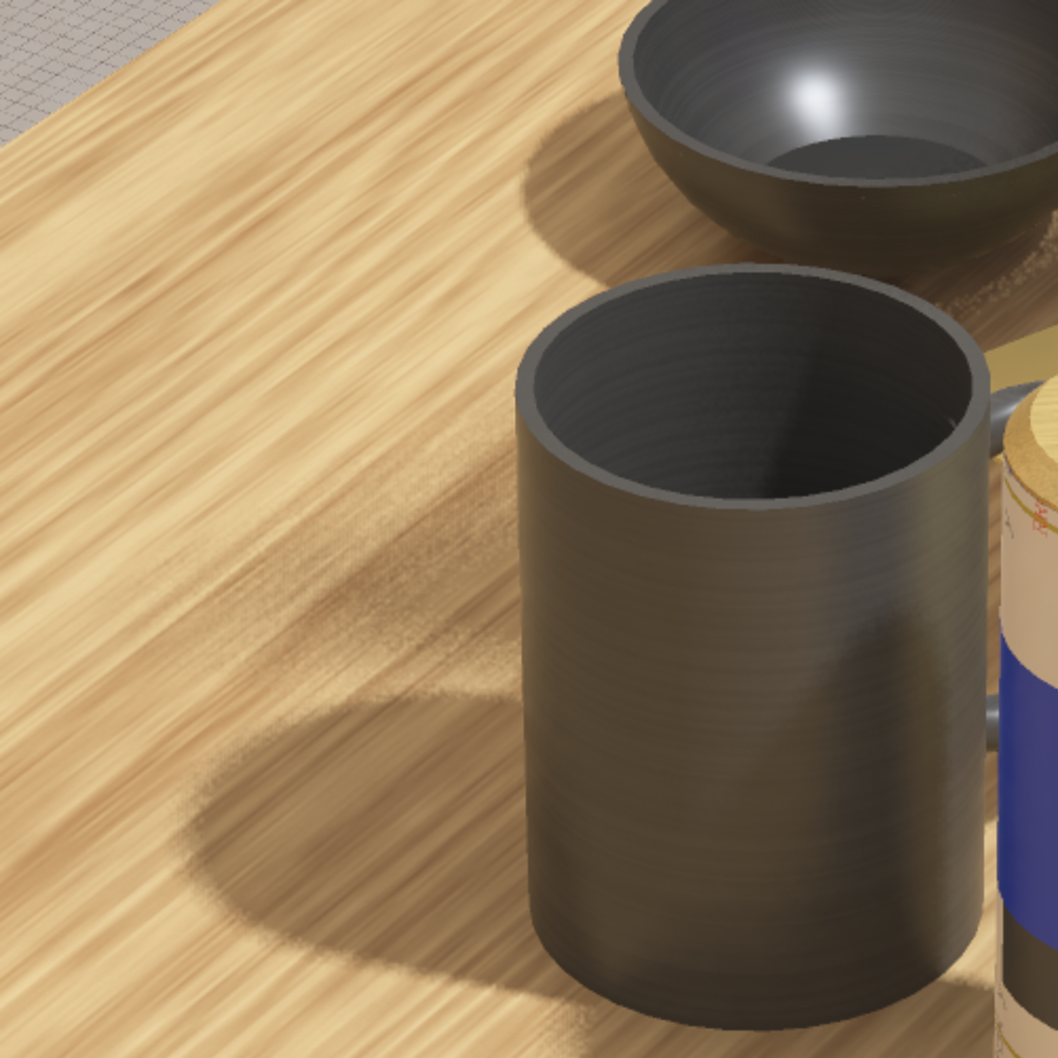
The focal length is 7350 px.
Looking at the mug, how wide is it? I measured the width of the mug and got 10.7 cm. 10.7 cm
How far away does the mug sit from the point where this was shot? 164.7 cm
